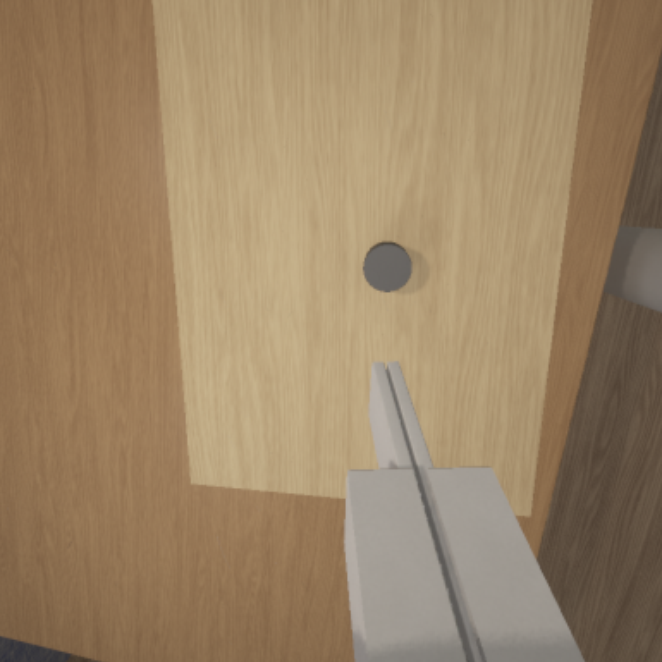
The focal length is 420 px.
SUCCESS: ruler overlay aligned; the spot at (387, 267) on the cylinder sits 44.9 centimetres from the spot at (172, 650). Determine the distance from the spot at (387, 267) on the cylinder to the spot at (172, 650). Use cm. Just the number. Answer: 44.9
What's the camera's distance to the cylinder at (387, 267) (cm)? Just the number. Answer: 28.1
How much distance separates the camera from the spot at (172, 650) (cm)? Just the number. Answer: 44.2
